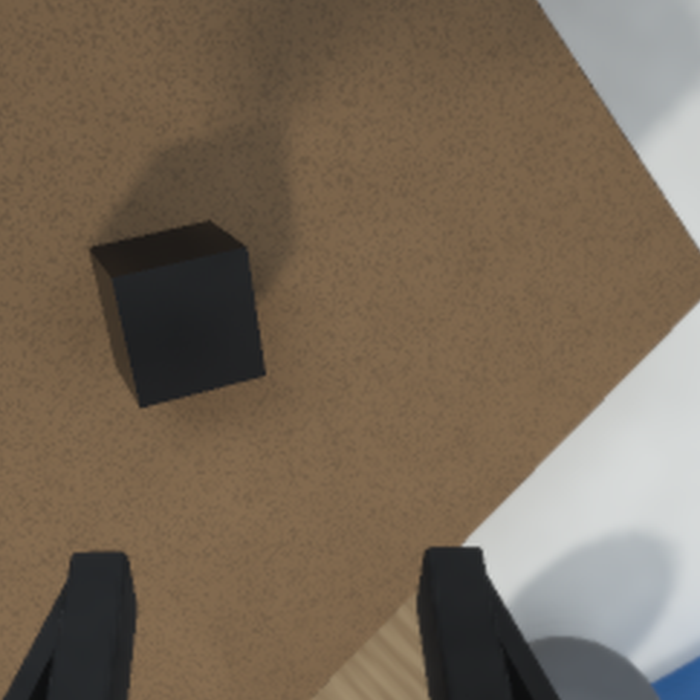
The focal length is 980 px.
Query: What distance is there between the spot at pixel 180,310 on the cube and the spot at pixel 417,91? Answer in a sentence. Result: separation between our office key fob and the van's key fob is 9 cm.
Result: Measured point to point, the spot at pixel 180,310 on the cube and the spot at pixel 417,91 are 6.9 cm apart.
